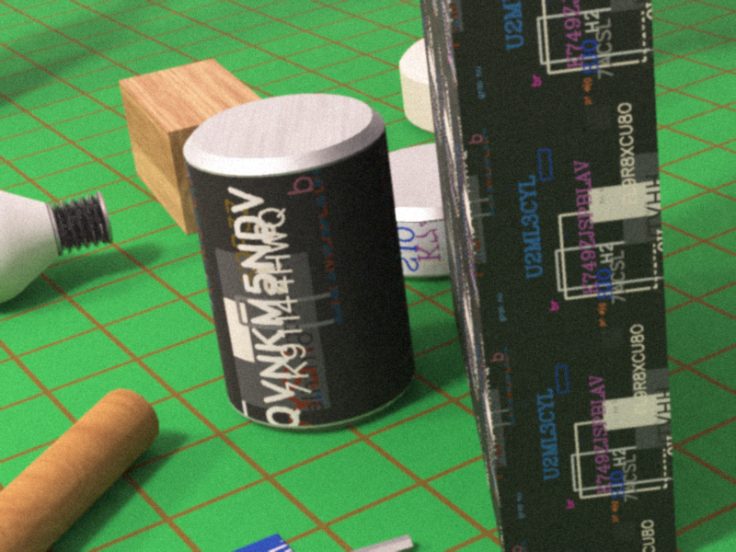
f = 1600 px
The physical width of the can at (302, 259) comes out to 73 mm.
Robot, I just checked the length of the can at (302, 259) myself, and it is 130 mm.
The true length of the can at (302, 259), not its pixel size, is 130 mm.
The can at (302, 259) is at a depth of 577 mm.
